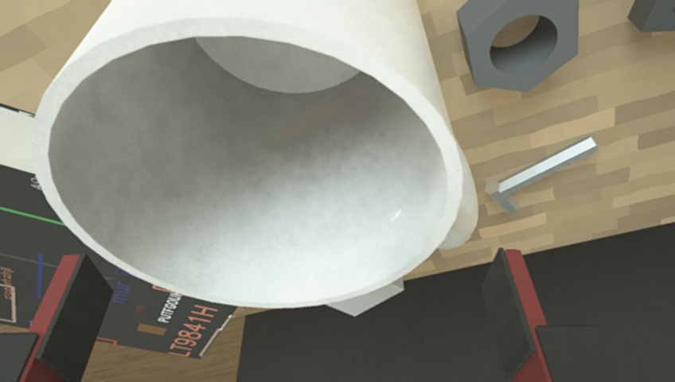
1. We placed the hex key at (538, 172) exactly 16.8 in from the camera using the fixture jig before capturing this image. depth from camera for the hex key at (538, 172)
16.8 in
